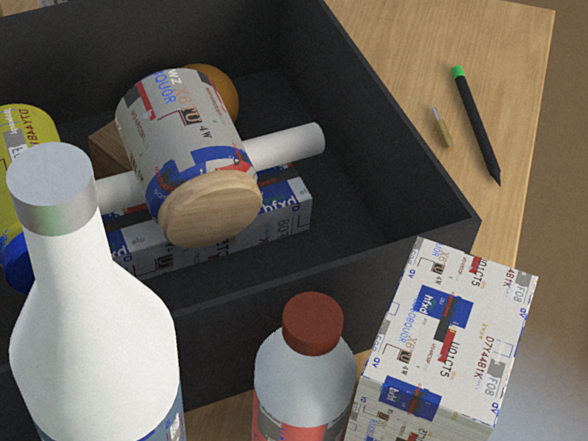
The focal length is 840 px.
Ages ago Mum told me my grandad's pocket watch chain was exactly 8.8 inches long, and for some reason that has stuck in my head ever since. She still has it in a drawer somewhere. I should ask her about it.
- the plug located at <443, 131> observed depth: 28.7 inches.
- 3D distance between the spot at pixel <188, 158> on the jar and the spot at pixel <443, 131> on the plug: 10.8 inches.
